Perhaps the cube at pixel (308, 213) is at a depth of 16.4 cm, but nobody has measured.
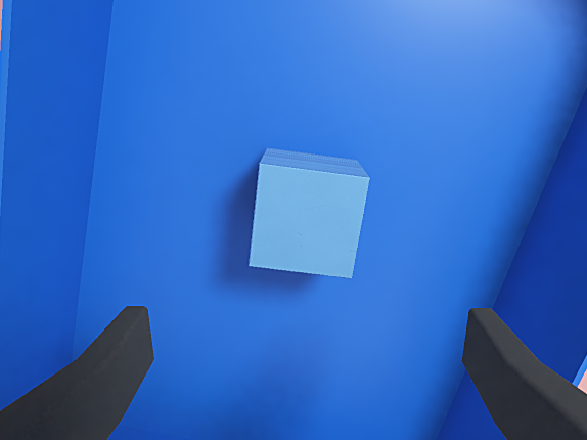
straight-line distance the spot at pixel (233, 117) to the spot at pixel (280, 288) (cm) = 8.5
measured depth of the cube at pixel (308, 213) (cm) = 16.5
